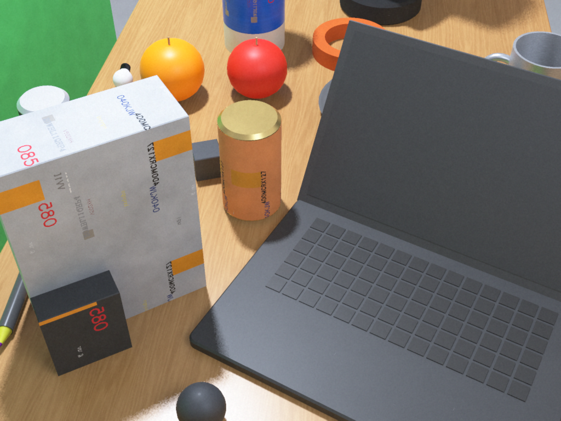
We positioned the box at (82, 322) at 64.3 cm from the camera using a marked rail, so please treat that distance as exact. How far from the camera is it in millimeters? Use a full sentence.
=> The z-distance from the camera to the box at (82, 322) is 643mm.
